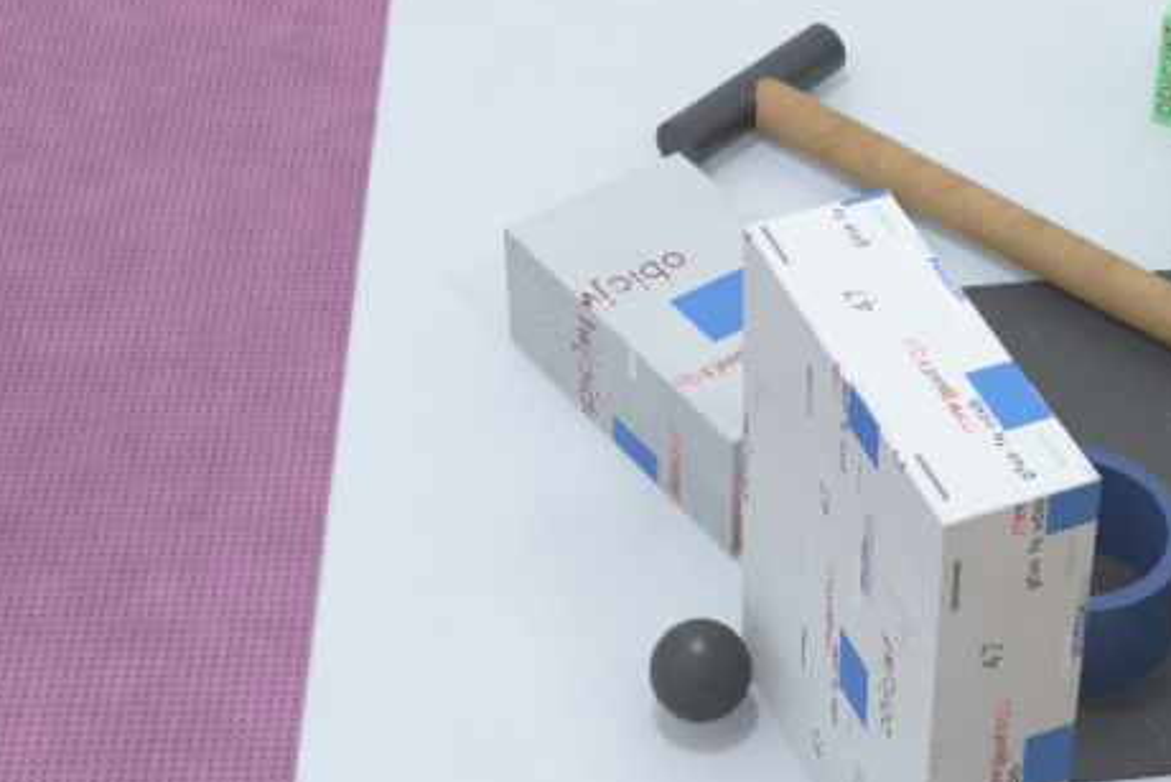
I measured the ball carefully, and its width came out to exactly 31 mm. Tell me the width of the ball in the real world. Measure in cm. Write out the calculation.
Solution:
Actual size = 3.1 cm (your figure)
No estimate is needed, so the answer is 3.1 cm.
